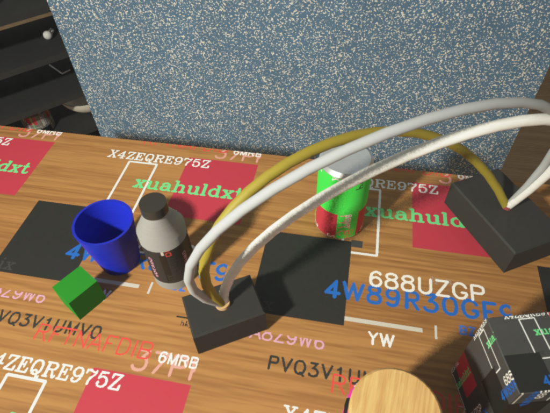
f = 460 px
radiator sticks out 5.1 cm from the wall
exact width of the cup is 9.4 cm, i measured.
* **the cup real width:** 9.4 cm
